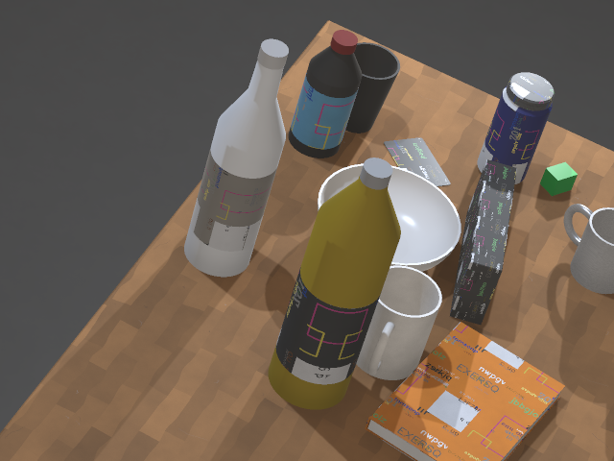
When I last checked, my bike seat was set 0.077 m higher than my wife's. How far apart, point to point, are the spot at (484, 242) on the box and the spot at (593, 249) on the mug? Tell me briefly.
approx 0.16 m

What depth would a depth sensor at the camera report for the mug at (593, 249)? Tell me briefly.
The mug at (593, 249) sits about 2.78 m away.

